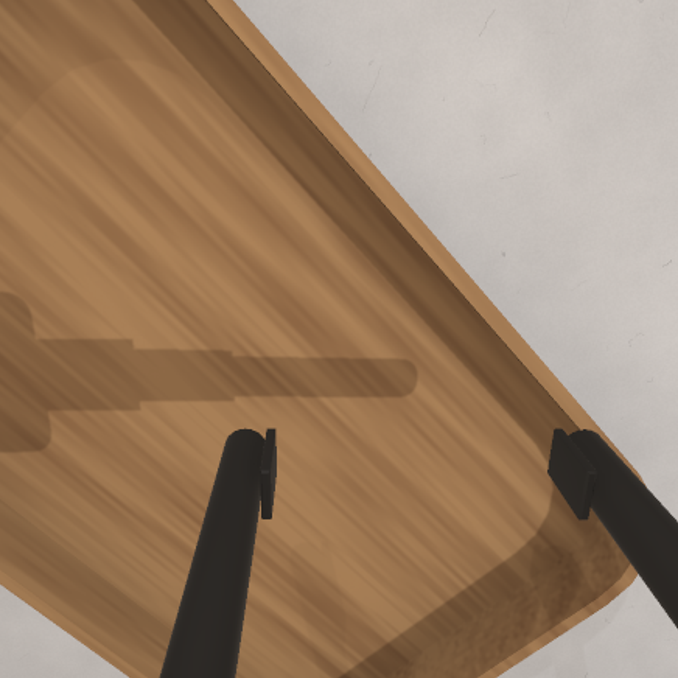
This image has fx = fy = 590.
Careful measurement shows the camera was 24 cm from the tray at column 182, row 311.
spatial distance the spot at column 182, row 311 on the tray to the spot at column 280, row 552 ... 12.5 cm.
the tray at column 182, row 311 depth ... 24 cm.
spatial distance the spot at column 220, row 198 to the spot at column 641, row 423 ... 20.9 cm.
